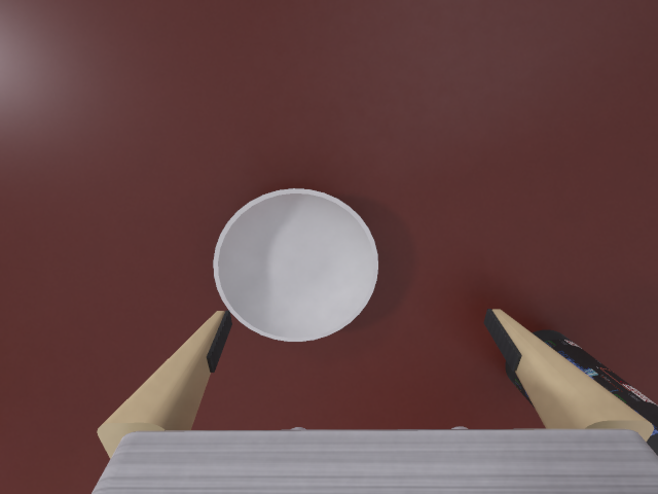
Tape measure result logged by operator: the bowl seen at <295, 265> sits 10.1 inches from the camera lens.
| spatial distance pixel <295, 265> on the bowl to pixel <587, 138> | 9.3 inches. |
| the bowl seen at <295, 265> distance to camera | 10.1 inches. |
